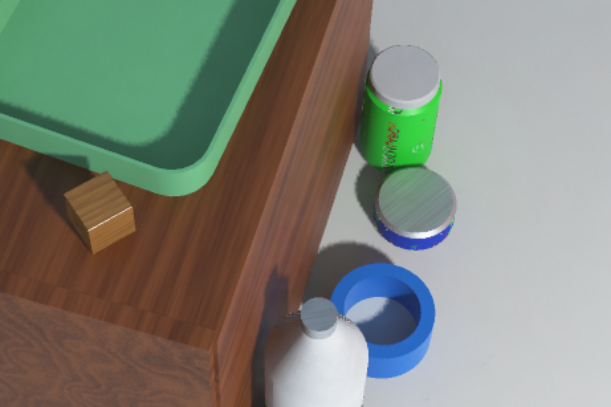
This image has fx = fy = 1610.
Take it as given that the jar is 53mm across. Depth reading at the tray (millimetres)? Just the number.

943

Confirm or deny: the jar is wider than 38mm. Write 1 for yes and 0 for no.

1

